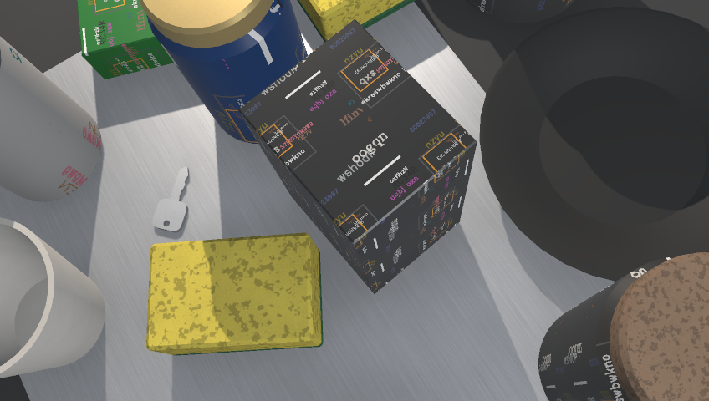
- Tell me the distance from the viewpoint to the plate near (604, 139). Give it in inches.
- Roughly 14.8 in
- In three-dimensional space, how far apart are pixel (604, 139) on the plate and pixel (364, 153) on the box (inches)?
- Roughly 7.2 in
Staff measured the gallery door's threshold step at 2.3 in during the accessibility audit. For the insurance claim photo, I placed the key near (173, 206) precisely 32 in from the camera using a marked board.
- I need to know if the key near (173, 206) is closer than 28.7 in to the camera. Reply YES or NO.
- NO
